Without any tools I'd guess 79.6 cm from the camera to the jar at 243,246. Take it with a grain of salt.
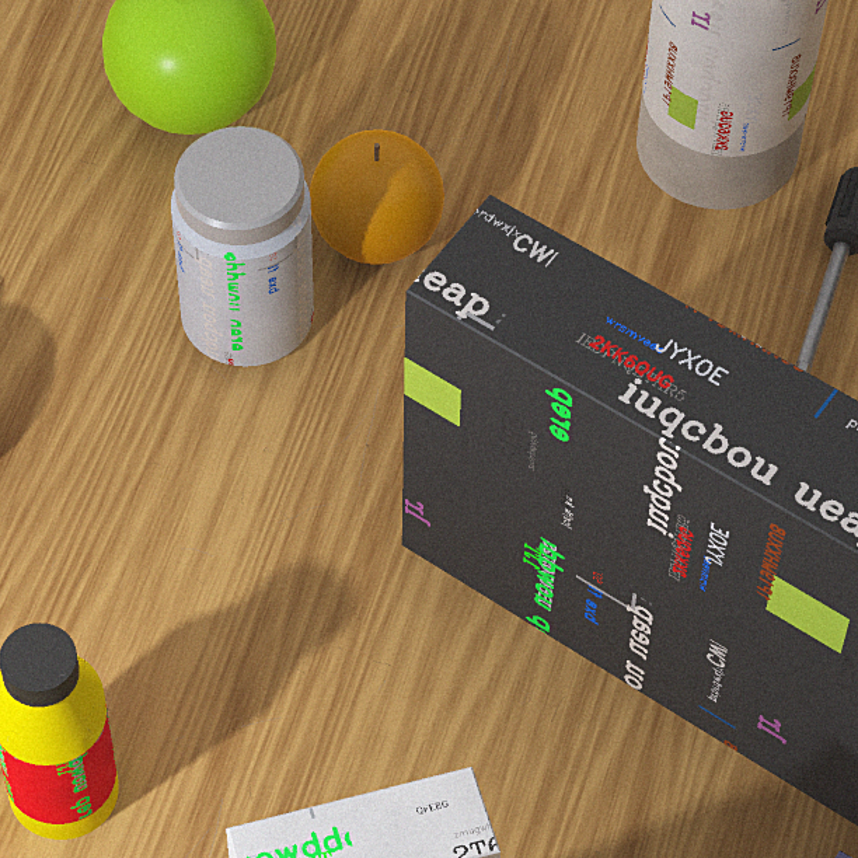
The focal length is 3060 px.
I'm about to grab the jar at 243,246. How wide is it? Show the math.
Depth ≈ 132.1 cm
Opposite edges: (175, 248), (310, 243)
Span in the image = √((310 - 175)² + (248 - 243)²) = 135 px
Actual span = depth · span in the image / focal length = 132.1 · 135 / 3060 = 5.8 cm
